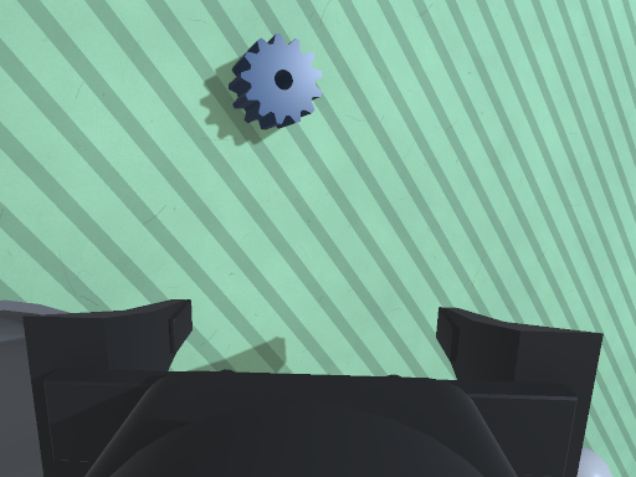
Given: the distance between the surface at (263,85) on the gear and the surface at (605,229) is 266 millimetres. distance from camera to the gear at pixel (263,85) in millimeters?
about 162 millimetres
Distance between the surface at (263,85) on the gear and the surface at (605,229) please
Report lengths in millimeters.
266 millimetres
